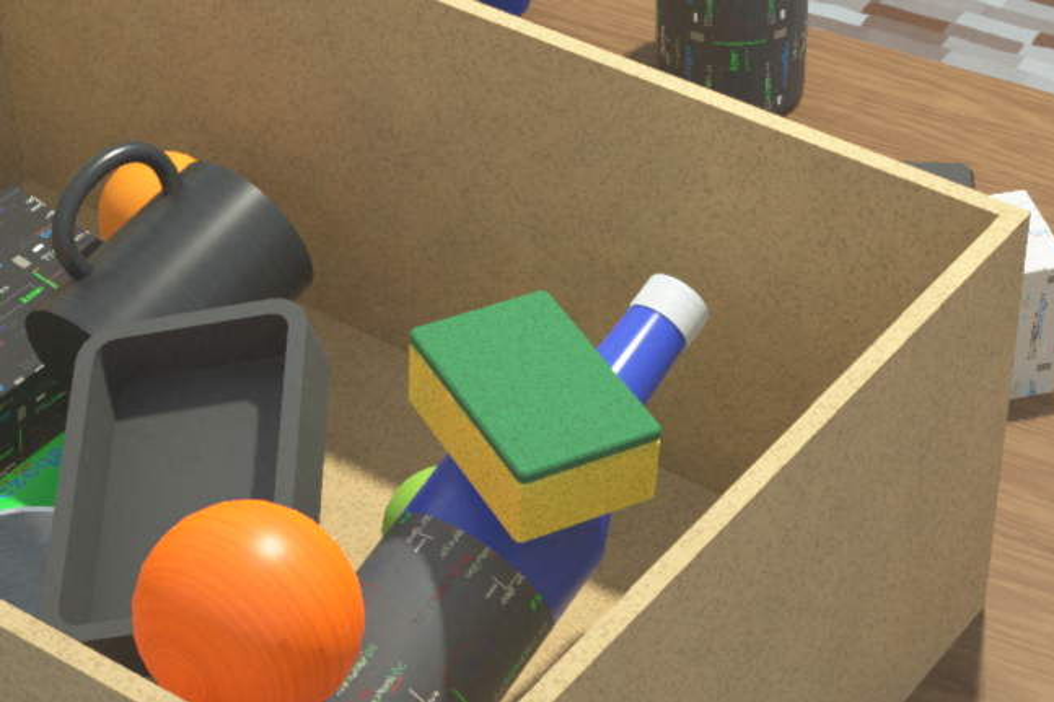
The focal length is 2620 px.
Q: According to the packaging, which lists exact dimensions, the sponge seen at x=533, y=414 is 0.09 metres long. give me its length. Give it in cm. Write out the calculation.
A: Physical size = 9.0 cm (given)
Answer: 9.0 cm
